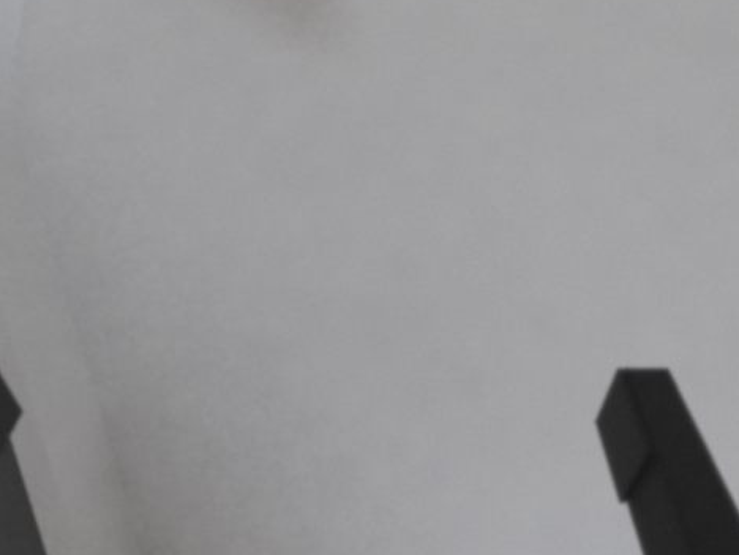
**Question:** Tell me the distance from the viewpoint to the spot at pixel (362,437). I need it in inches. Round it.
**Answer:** I'd say 6 in.

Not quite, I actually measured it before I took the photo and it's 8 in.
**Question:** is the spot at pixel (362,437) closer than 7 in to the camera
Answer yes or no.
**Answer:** No.

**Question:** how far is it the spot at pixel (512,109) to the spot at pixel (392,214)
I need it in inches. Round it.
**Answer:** It comes to 2 in.

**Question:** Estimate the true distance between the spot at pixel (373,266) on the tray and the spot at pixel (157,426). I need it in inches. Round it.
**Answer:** I get 3 in.

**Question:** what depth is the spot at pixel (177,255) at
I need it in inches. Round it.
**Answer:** 8 in from the camera.

